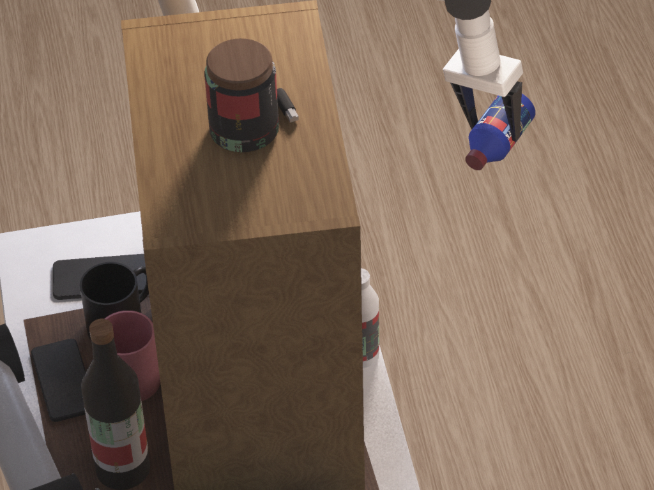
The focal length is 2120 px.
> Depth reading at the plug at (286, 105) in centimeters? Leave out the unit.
262
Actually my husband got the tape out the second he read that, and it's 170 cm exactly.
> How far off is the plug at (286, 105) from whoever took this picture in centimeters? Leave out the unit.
170
